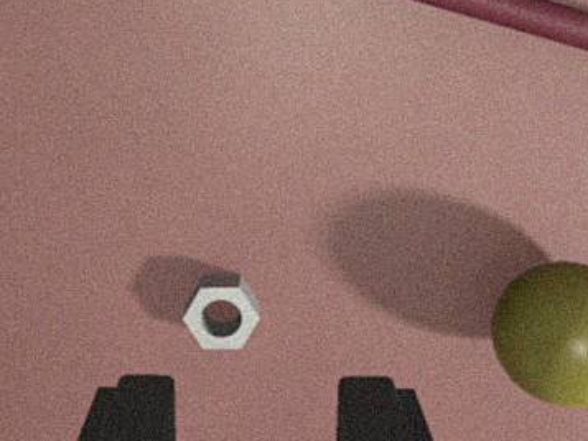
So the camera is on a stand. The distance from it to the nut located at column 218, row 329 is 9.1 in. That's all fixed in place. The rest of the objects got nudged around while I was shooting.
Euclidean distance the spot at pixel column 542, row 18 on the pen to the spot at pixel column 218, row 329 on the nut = 4.9 in
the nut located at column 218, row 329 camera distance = 9.1 in
